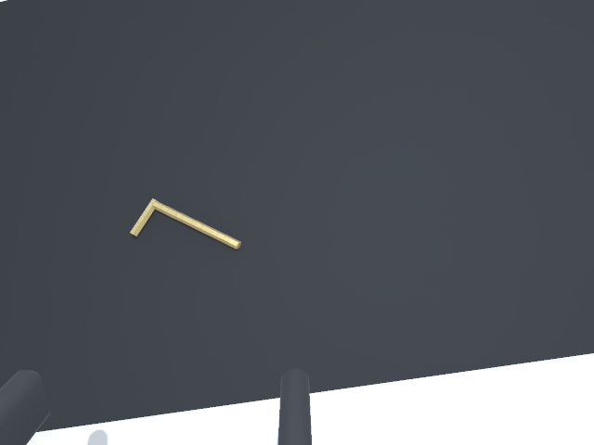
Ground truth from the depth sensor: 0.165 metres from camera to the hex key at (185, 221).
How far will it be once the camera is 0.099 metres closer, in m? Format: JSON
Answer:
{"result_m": 0.066}
